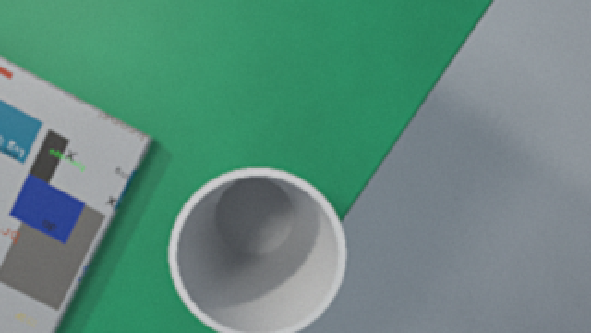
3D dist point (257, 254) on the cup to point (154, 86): 10.8 cm.
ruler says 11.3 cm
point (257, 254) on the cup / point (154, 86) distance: 11.3 cm.
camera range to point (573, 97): 136 cm.
